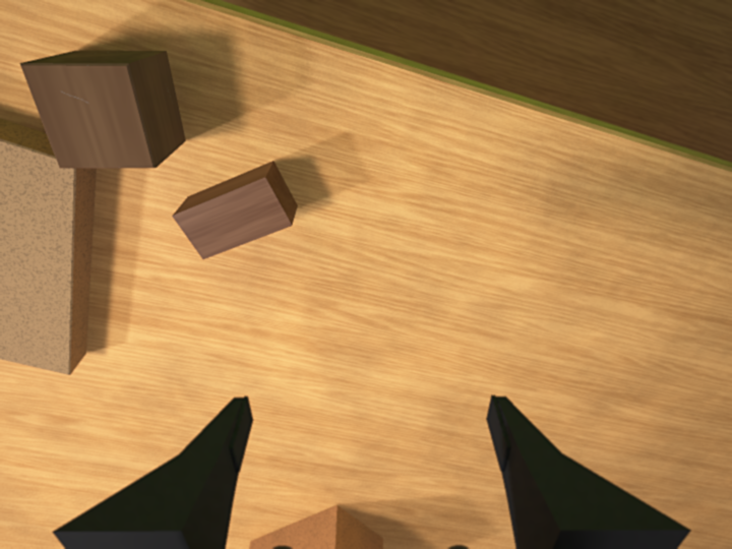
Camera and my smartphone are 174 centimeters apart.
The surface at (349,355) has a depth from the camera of 32 centimeters.
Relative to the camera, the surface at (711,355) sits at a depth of 33 centimeters.
